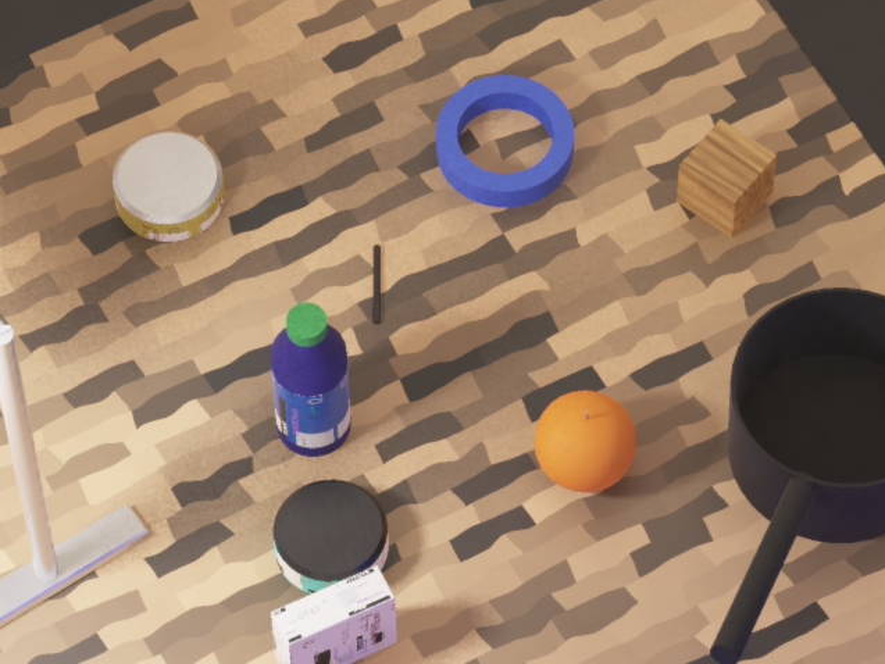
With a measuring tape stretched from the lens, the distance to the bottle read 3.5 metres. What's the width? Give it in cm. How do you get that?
Depth ≈ 350.0 cm (from the question)
Edges: (272, 382), (347, 377)
Size in pixels = √((347 − 272)² + (382 − 377)²) = 75 px
Focal length ≈ 4270 px
True size = depth × size in pixels / focal length = 350.0 × 75 / 4270 = 6.1 cm
